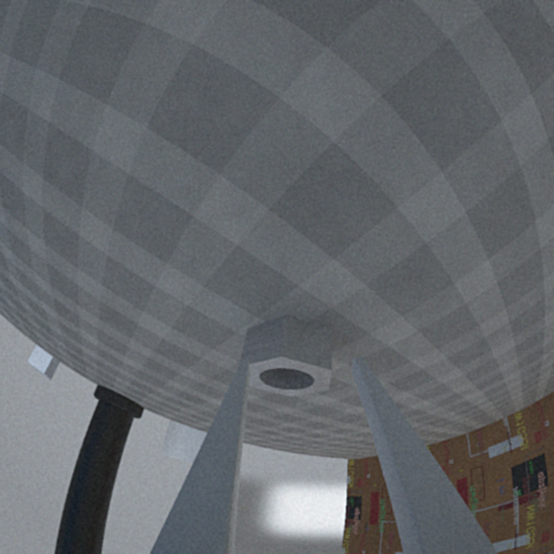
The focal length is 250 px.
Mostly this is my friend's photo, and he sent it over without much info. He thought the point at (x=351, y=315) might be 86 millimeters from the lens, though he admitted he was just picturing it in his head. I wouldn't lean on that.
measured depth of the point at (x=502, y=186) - 51 millimeters
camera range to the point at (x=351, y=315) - 99 millimeters
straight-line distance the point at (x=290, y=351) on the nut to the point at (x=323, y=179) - 62 millimeters
